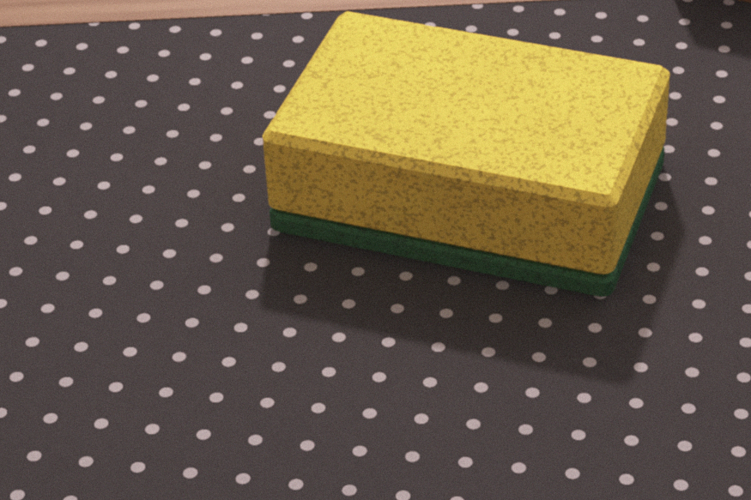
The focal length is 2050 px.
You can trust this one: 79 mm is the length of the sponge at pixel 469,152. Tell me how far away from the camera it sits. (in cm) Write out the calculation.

Physical size ≈ 7.9 cm (from the question)
Edges: (278, 110), (654, 186)
Size in the image = √((654 − 278)² + (186 − 110)²) = 384 px
Depth = focal length × physical size ÷ size in the image = 2050 × 7.9 ÷ 384 = 42.2 cm
